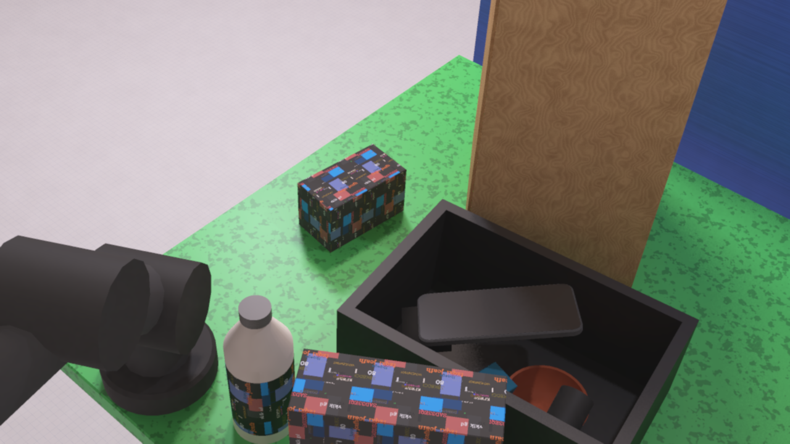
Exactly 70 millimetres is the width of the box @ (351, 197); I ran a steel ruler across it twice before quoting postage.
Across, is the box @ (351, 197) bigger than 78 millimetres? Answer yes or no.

No

